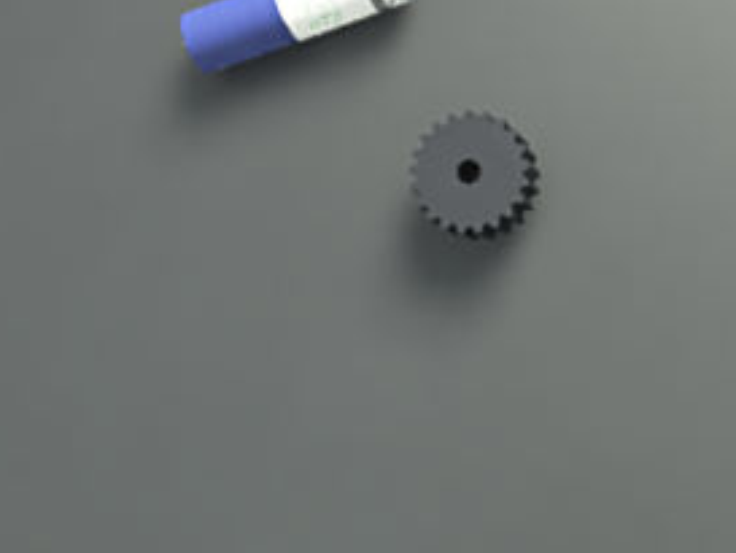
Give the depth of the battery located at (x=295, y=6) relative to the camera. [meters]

0.372 metres from the camera.

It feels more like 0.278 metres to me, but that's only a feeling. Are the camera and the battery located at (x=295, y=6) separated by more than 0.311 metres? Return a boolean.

true

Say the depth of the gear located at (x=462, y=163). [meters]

Roughly 0.356 metres.

